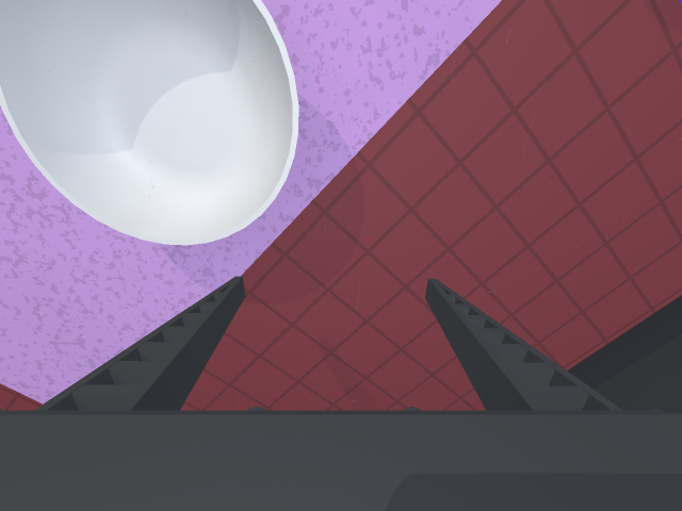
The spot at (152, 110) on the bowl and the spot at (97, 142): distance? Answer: Roughly 0.036m in a straight line.
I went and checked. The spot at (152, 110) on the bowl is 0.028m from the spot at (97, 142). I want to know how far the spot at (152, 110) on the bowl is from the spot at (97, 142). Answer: I get 0.028m.
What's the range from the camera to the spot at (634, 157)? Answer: 0.136m from the camera.
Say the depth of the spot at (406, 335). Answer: Depth: 0.171m.
